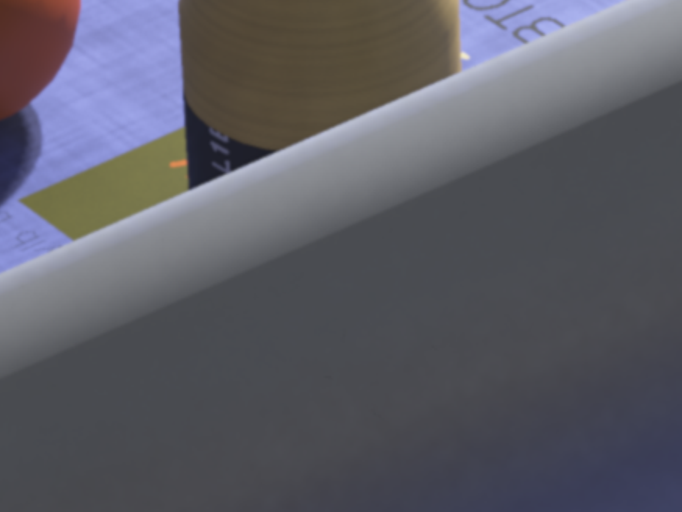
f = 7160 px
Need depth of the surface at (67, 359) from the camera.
0.964m
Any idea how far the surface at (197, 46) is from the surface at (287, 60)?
0.021m
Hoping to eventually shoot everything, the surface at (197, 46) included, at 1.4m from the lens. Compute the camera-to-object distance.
1.348m
